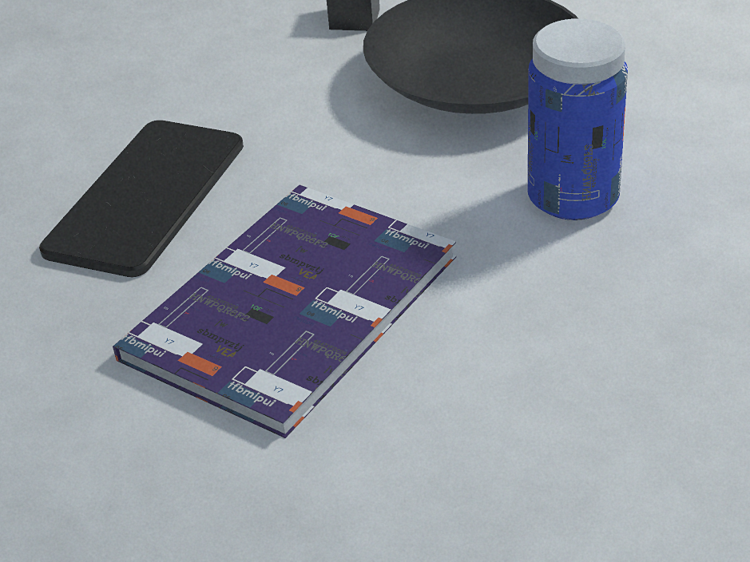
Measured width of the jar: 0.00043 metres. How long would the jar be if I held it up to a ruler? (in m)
0.129 metres.

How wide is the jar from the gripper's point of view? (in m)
I think there's been a mix-up: it looks like 0.06 metres, not 0.00043 metres.

